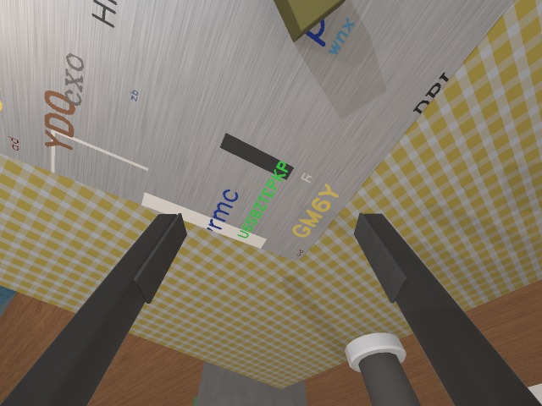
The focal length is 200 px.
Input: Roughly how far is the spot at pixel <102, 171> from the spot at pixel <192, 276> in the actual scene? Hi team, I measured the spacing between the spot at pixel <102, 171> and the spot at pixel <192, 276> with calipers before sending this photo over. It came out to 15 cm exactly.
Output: 15 cm.
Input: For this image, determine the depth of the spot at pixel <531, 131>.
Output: 17.7 cm.
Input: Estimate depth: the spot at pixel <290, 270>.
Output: 25.5 cm.
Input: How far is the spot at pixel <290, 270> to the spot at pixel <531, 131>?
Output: 26.3 cm.
